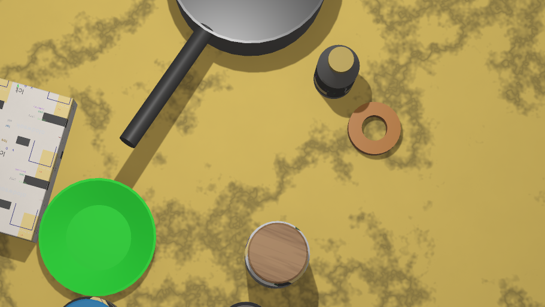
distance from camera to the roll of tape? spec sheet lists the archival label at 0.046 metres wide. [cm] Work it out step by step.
True span ≈ 6.6 cm
Opposite edges: (347, 128), (400, 128)
Span in the image = 400 - 347 = 53 px
Focal length ≈ 1680 px
Distance = focal length × true span / span in the image = 1680 × 6.6 / 53 = 209.2 cm
